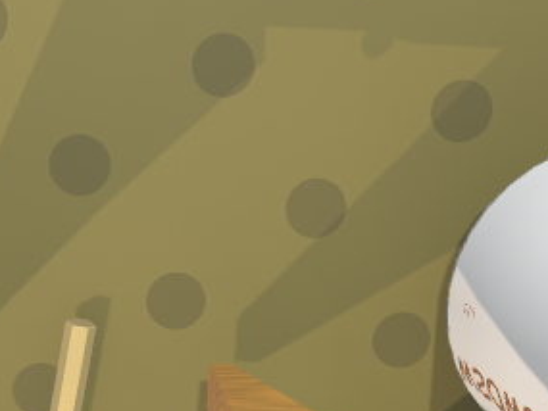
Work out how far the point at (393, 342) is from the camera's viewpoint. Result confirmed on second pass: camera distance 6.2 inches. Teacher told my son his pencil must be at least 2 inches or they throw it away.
6.2 inches.

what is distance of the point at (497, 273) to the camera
About 5.4 inches.

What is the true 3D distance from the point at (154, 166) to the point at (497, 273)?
About 2.8 inches.

